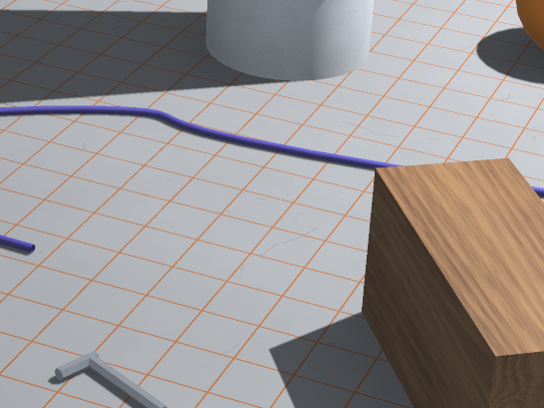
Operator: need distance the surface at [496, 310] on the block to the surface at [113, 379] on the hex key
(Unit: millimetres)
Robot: 129
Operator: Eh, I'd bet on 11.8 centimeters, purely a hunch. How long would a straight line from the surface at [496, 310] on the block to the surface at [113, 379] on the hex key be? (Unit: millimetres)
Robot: 129
